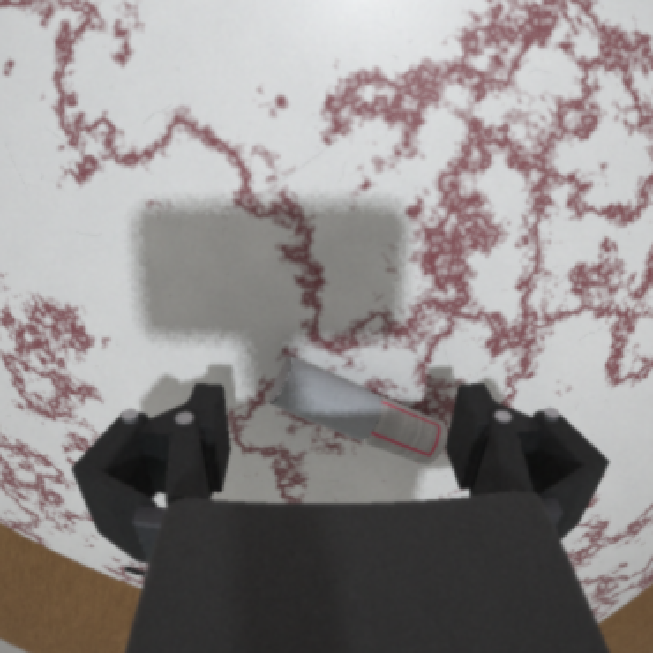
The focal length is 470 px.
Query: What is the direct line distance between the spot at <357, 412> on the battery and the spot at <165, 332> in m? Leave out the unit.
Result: 0.074
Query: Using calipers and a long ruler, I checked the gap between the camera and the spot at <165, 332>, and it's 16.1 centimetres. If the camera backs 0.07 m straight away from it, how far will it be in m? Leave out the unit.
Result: 0.231
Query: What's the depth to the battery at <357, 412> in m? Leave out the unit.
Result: 0.156
